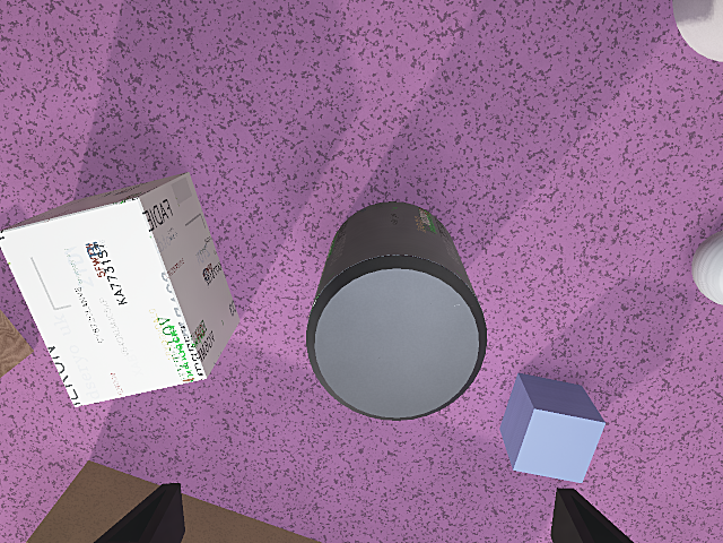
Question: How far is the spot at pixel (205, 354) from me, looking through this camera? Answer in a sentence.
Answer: I'd estimate 290 millimeters.

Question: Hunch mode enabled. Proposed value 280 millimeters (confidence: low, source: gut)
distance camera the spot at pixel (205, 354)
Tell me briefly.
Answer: Roughly 290 millimeters.

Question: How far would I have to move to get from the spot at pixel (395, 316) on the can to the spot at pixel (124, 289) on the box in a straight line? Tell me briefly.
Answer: Roughly 130 millimeters.

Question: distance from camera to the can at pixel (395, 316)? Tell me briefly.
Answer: Roughly 230 millimeters from the viewpoint.

